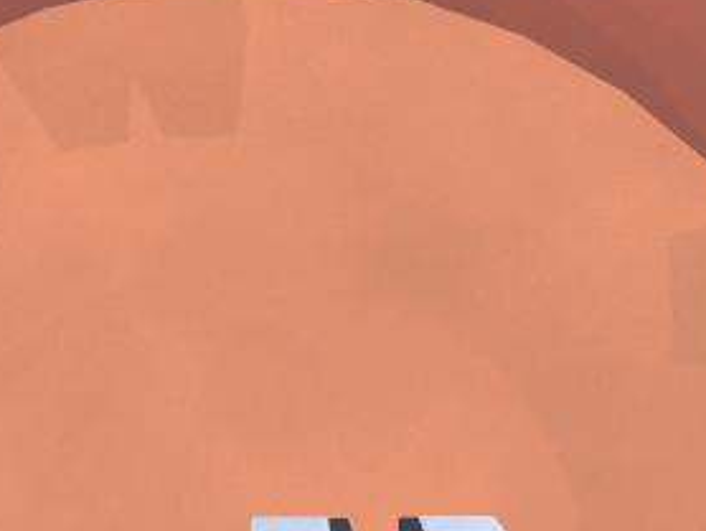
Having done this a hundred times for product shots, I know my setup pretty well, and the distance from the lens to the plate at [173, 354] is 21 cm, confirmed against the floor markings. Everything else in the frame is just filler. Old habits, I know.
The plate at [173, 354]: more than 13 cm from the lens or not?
yes
